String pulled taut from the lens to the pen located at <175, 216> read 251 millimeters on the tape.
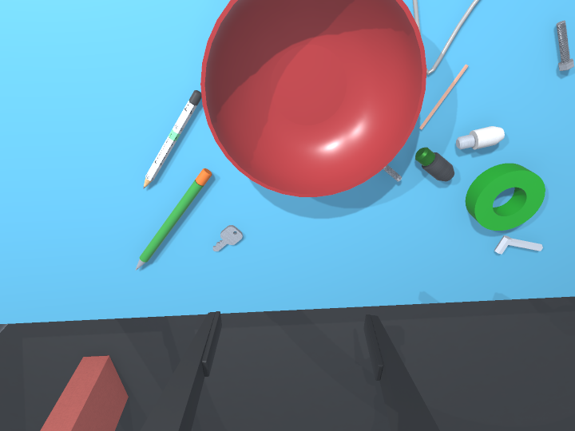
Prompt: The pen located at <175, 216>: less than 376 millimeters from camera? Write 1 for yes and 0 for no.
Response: 1

